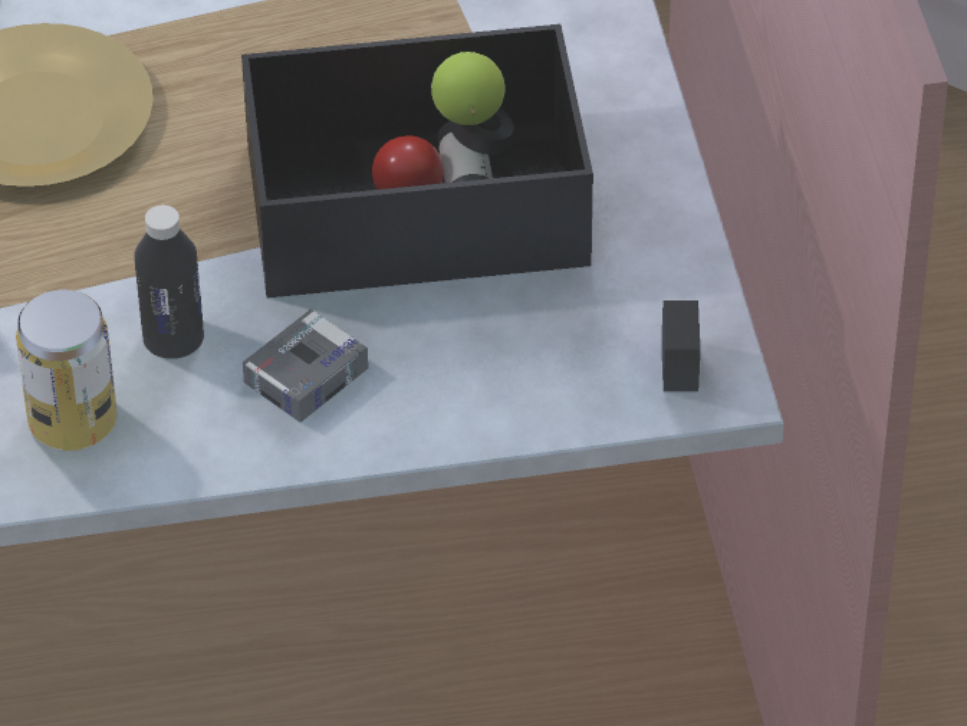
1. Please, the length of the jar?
Roughly 0.15 meters
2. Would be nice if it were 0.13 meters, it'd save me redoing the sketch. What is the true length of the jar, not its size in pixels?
Roughly 0.15 meters
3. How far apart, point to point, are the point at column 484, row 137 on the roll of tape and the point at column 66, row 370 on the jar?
Roughly 0.49 meters
